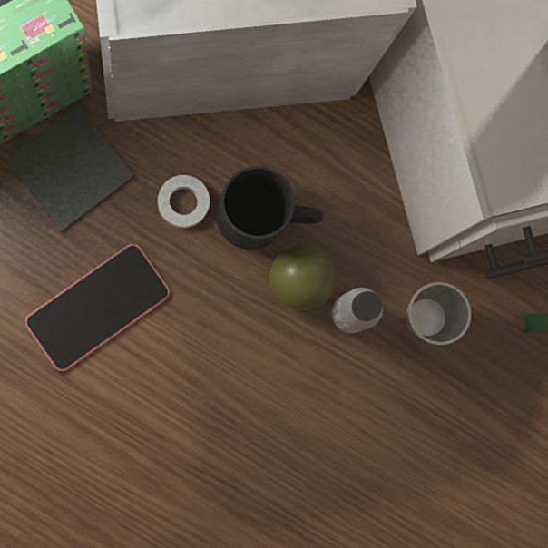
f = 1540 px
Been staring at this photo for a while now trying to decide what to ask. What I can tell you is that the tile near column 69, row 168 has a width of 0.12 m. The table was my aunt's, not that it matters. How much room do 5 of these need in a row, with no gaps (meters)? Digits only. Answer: 0.6
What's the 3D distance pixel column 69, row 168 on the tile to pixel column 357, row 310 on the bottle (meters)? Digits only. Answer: 0.43
